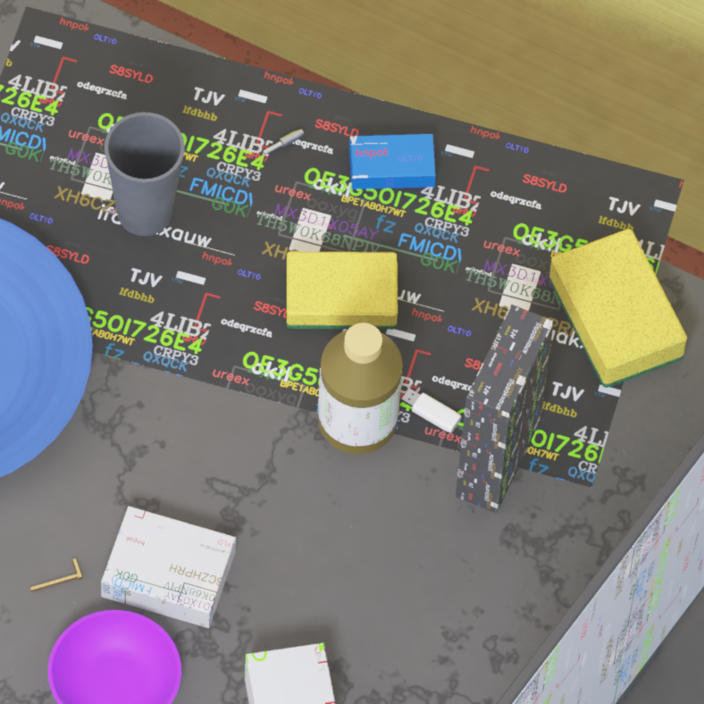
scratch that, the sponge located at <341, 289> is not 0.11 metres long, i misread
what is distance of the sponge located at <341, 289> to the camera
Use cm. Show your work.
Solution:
Physical size ≈ 9.1 cm
Endpoints: (287, 290), (397, 290)
Apparent size = 397 - 287 = 110 px
Focal length ≈ 5630 px
Depth = focal length * physical size / apparent size = 5630 * 9.1 / 110 = 465.8 cm
